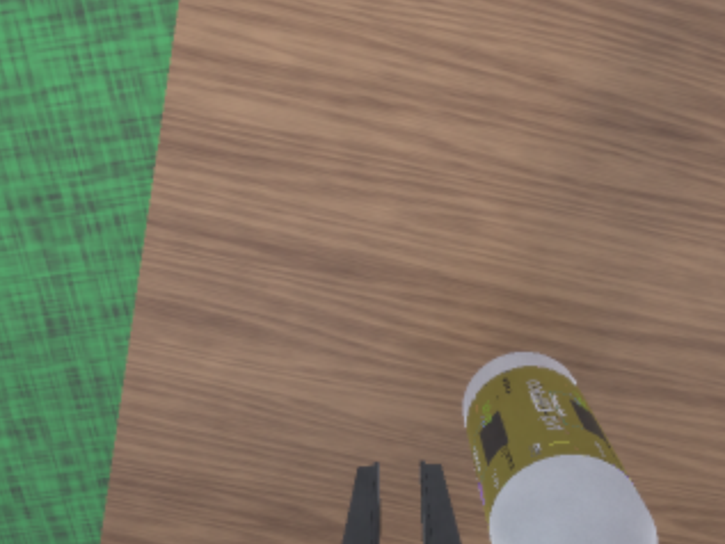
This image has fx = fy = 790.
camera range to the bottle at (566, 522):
22.7 centimeters.
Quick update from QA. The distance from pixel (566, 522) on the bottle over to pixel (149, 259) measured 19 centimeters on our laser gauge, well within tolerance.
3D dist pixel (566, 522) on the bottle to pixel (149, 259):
19 centimeters.
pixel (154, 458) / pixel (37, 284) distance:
8.9 centimeters.
